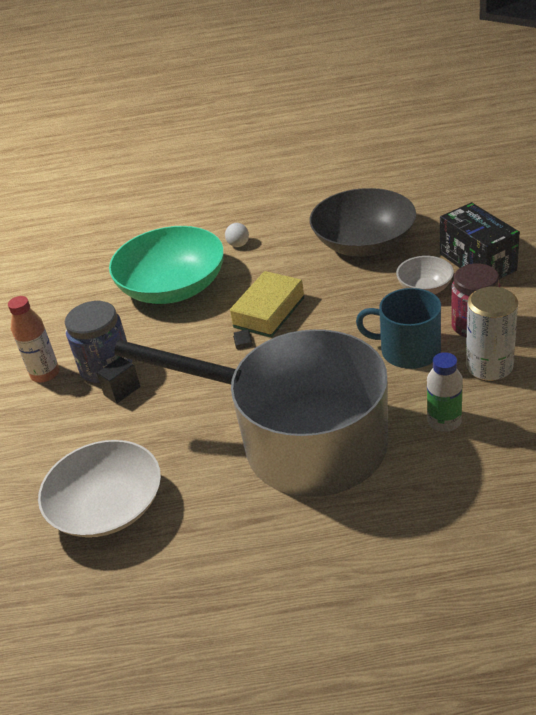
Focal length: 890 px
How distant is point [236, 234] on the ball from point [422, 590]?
76.7cm
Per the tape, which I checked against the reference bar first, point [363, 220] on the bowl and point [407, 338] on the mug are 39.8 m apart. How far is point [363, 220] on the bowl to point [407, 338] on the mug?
That 39.8 m doesn't fit this picture. I'd estimate 39.8cm.
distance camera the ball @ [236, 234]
156.3cm
